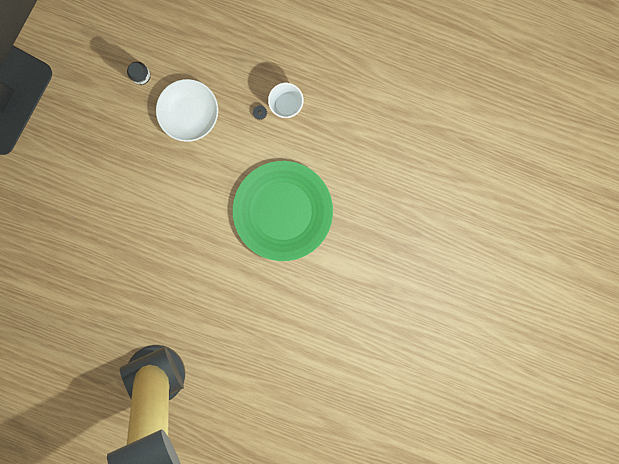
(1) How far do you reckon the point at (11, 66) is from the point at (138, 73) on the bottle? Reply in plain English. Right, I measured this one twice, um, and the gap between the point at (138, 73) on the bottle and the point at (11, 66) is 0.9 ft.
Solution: The stated value is 0.9 ft.
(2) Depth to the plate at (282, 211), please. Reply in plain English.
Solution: It's 10.2 ft away.
